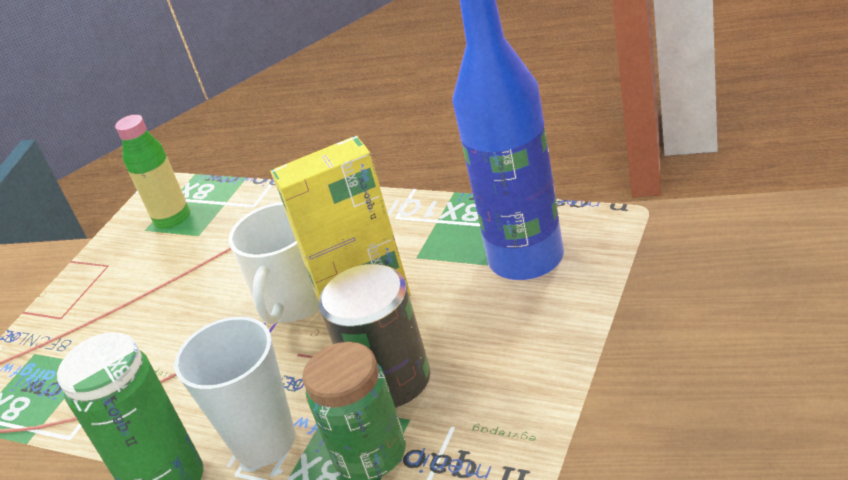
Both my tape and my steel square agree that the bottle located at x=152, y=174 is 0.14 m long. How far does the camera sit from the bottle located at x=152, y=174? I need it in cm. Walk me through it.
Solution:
Actual span ≈ 14.0 cm (from the question)
Opposite edges: (126, 117), (174, 225)
Span in the image = √((174 - 126)² + (225 - 117)²) = 118 px
Focal length ≈ 1000 px
Depth = focal length × actual span / span in the image = 1000 × 14.0 / 118 = 118.6 cm
